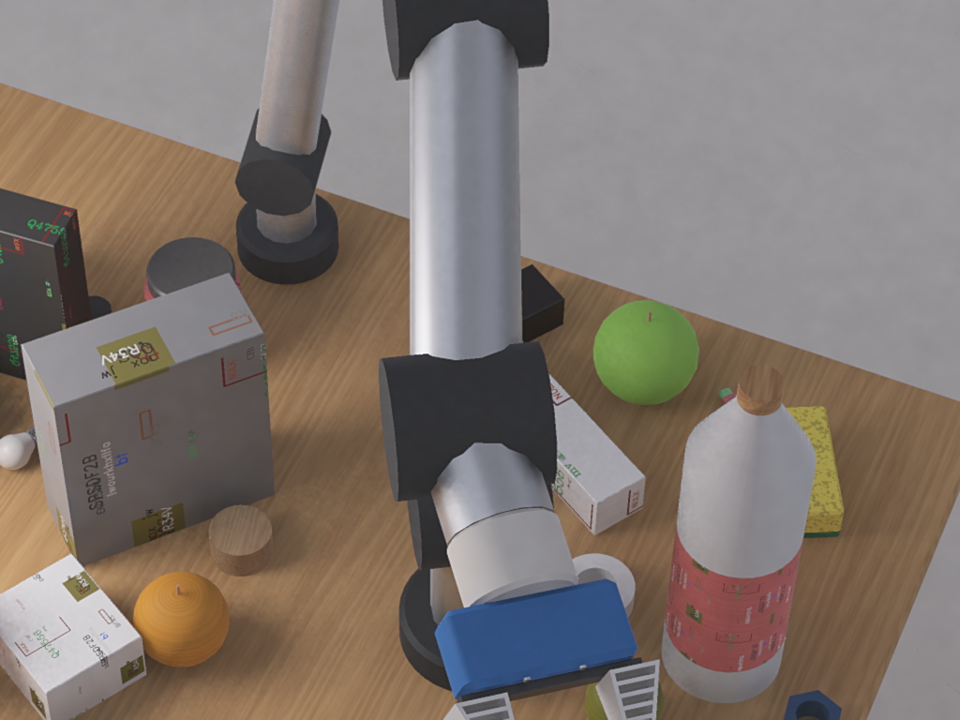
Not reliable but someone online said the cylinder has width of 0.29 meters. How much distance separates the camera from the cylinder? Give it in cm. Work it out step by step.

Actual span ≈ 4.7 cm
Edges: (209, 540), (272, 540)
Apparent span = 272 − 209 = 63 px
Focal length ≈ 2800 px
Depth = focal length × actual span ÷ apparent span = 2800 × 4.7 ÷ 63 = 208.9 cm
